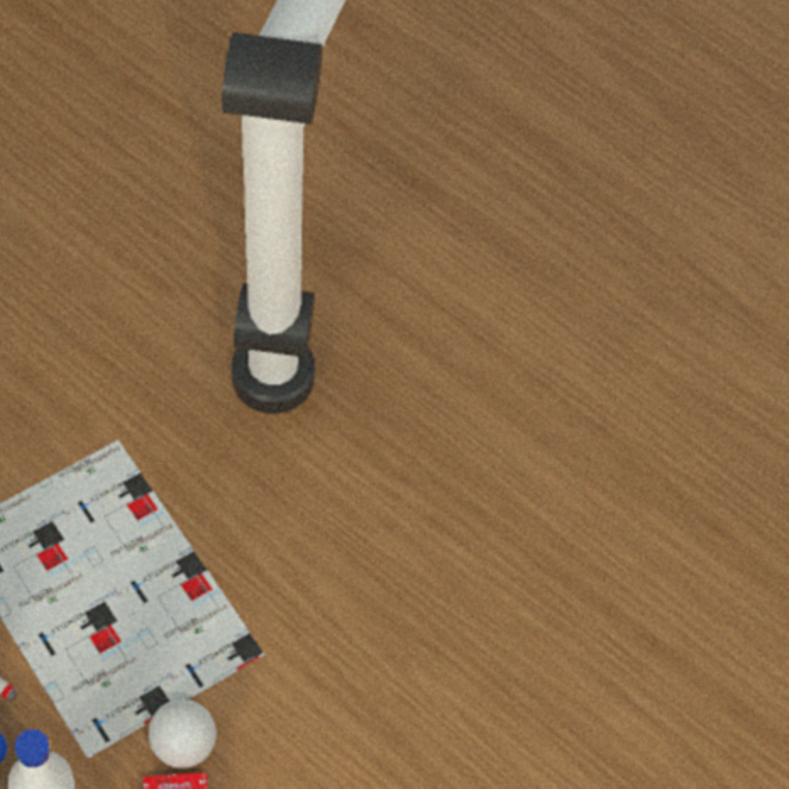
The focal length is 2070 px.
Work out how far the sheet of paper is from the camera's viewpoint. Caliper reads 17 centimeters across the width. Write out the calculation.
Real size = 17.0 cm (given)
Edge pixels: (19, 647), (187, 543)
Size in pixels = sqrt((187 - 19)^2 + (647 - 543)^2) = 198 px
Distance = focal length * real size / size in pixels = 2070 * 17.0 / 198 = 177.7 cm
